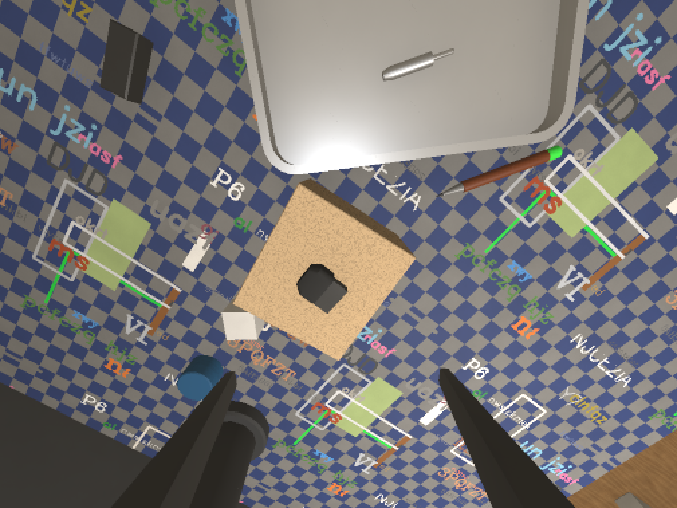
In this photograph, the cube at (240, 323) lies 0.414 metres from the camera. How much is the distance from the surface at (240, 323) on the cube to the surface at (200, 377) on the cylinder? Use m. Straight line: 0.117 metres.
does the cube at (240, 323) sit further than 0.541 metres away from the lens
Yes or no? No
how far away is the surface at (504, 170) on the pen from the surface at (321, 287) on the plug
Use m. I get 0.278 metres.
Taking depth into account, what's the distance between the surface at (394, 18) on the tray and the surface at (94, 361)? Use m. Straight line: 0.662 metres.
